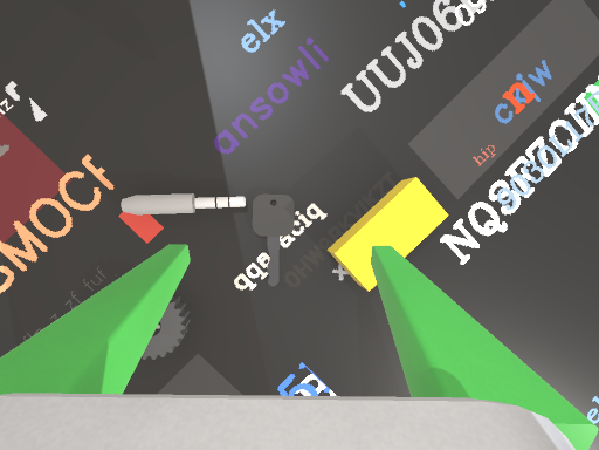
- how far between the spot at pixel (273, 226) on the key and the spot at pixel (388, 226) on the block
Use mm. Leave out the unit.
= 69
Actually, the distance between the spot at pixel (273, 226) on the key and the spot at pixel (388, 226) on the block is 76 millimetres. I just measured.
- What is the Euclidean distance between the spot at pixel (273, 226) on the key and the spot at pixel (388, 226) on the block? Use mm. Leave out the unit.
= 76
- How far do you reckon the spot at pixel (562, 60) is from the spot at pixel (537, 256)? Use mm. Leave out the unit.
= 148
